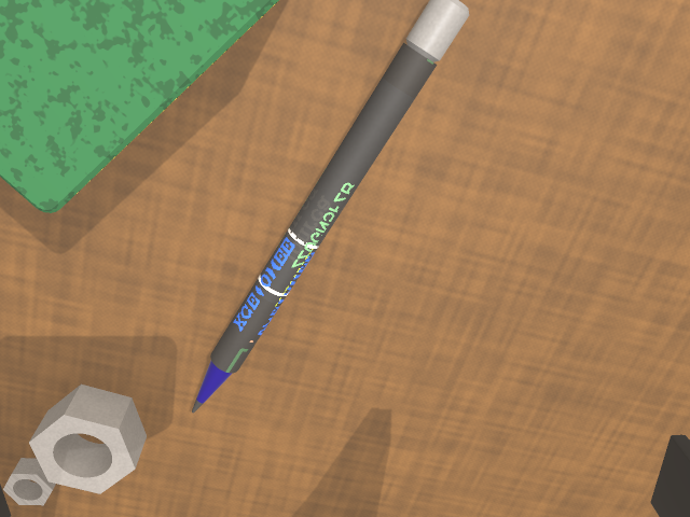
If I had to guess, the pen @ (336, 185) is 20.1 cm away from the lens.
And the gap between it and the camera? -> 13.9 cm
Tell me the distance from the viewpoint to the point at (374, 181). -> 14.8 cm
